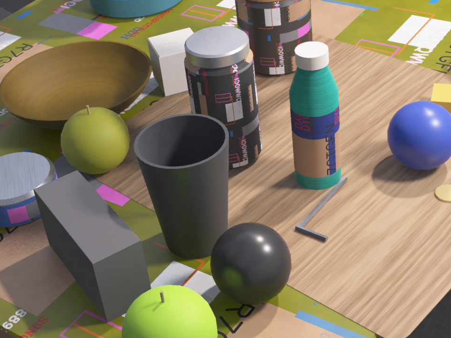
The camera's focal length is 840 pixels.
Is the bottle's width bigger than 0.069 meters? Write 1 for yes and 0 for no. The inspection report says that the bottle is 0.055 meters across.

0

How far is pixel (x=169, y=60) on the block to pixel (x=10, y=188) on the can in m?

0.311

